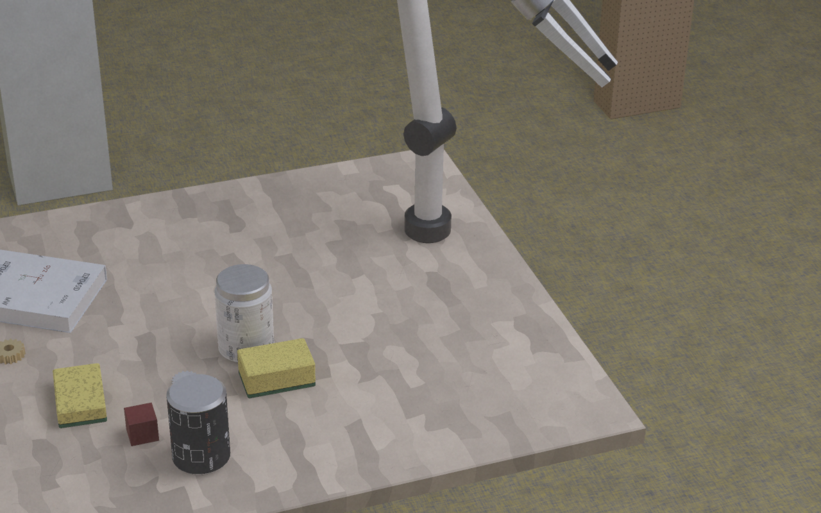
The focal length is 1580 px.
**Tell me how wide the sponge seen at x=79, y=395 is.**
0.06 meters.

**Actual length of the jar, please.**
0.11 meters.

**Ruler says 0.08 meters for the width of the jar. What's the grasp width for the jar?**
0.08 meters.

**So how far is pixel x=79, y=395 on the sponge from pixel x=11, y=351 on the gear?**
0.17 meters.

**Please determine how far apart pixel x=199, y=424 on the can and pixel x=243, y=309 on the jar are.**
0.24 meters.

